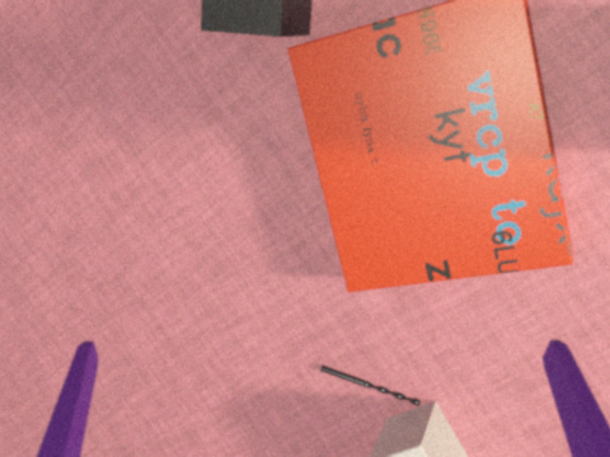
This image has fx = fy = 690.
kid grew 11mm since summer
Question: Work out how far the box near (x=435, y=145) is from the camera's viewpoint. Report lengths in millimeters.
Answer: 281

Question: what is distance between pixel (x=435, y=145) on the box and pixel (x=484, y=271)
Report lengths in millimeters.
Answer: 56

